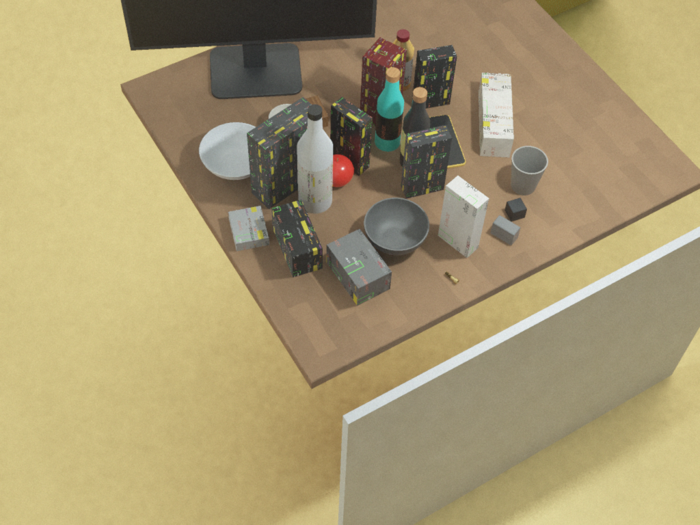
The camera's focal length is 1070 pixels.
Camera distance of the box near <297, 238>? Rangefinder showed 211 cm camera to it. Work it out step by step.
Depth ≈ 211.0 cm (given)
So the depth is 211.0 cm.
